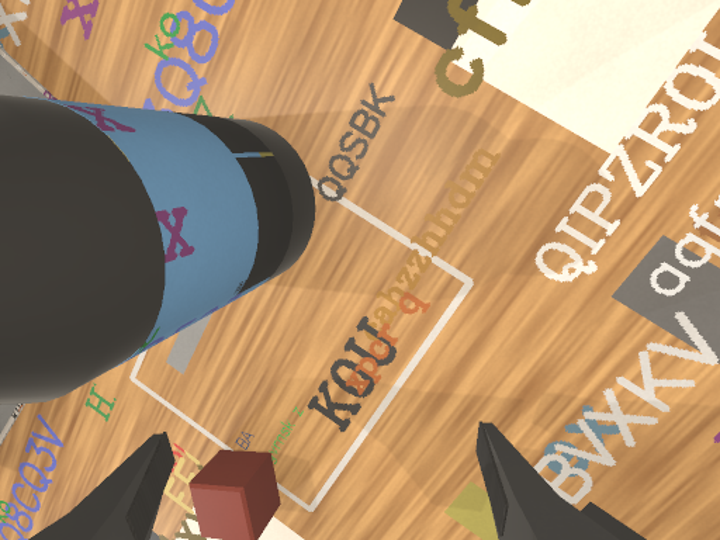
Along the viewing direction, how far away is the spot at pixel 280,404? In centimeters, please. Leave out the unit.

15.1

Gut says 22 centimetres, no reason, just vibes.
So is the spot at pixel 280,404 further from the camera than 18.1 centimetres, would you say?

nope

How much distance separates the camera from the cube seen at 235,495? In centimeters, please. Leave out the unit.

14

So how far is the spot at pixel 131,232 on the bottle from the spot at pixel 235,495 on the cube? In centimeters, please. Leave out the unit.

10.1

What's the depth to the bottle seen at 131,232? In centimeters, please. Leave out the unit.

6.7

